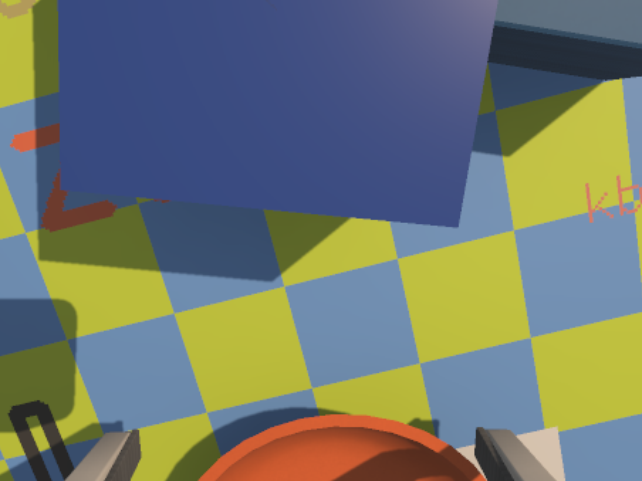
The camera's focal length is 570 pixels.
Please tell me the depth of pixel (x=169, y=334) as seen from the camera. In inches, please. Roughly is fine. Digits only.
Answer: 5
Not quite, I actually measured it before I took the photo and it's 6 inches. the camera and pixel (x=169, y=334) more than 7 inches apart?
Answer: No
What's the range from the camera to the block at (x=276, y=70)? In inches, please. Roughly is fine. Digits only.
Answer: 3
